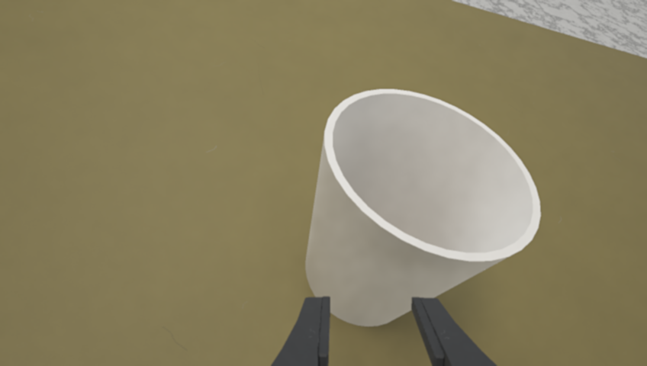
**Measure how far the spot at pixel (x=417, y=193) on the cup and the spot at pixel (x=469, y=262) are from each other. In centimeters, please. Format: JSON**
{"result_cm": 8.6}

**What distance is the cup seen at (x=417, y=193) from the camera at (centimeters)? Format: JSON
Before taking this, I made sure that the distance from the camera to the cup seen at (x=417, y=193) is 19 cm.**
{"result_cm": 19}

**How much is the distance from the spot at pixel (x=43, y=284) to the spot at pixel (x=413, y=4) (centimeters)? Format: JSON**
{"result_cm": 44.1}

